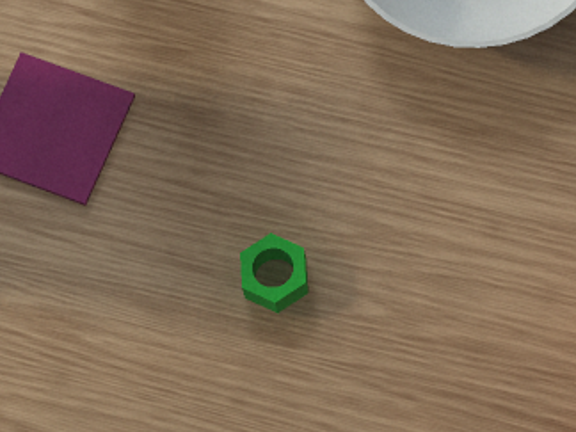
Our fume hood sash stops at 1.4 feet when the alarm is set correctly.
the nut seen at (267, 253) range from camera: 7.4 feet.
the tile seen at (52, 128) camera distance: 7.5 feet.
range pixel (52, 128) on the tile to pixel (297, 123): 0.4 feet.
